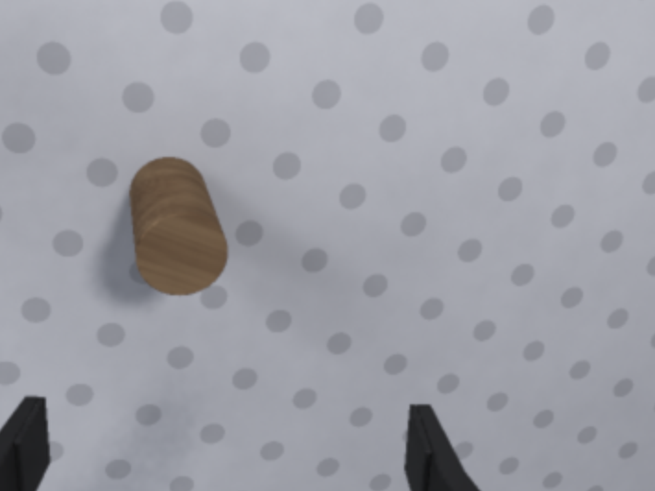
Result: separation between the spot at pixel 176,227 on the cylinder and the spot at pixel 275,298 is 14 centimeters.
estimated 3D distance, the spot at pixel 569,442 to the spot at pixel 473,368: 12.4 centimeters.
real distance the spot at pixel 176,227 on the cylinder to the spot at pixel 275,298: 14 centimeters.
